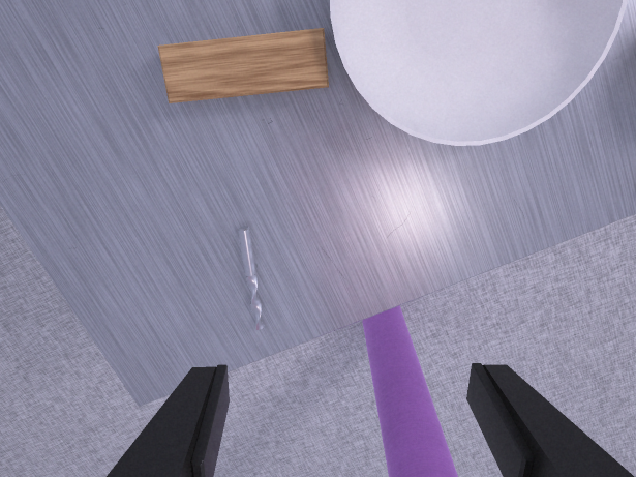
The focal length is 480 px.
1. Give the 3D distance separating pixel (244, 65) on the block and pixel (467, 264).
Around 24.2 cm.
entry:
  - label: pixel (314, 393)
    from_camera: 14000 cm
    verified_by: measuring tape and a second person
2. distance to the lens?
About 117.3 cm, going by the photo. Is 14000 cm a typo?
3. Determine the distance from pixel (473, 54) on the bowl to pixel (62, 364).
Around 116.7 cm.
